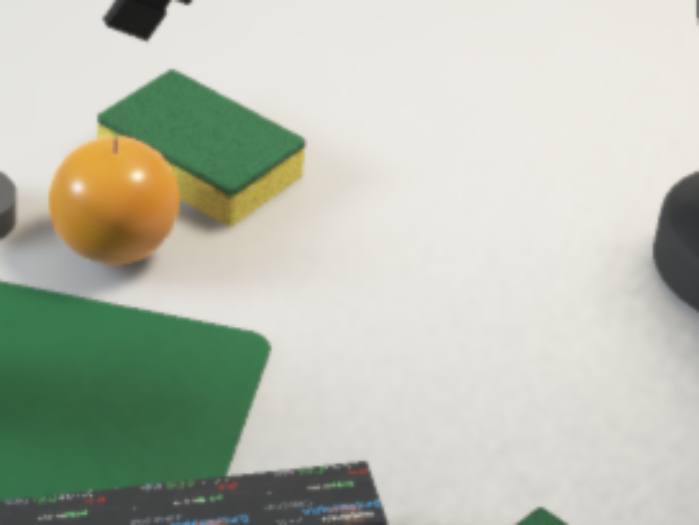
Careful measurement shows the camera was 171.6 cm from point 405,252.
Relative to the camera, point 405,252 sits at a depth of 171.6 cm.
